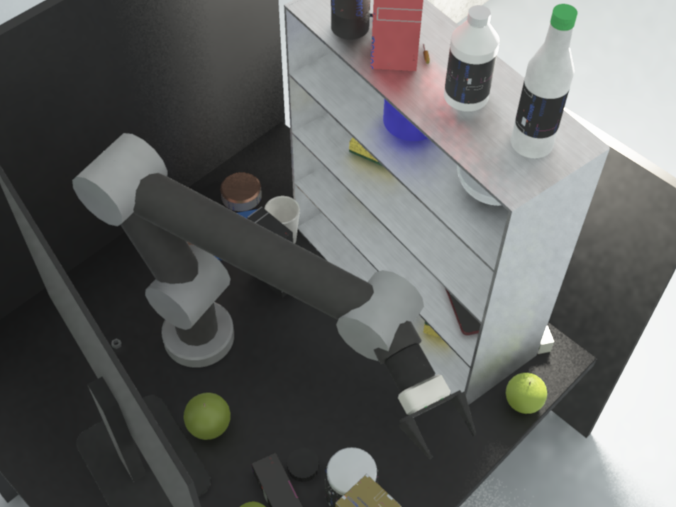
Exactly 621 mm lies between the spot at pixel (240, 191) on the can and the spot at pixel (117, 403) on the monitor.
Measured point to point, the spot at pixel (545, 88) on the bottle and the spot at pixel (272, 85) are 861 mm apart.
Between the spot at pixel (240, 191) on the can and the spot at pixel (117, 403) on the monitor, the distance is 621 mm.
